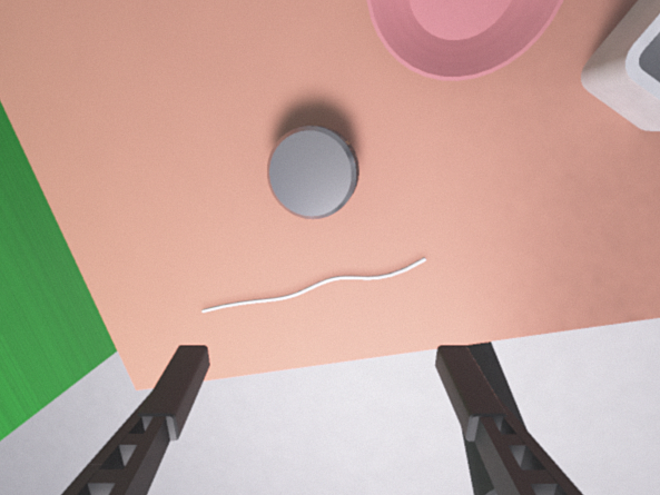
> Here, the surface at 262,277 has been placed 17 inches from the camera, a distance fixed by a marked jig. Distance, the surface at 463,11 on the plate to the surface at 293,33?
6 inches.
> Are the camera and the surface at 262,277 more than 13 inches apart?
Yes.
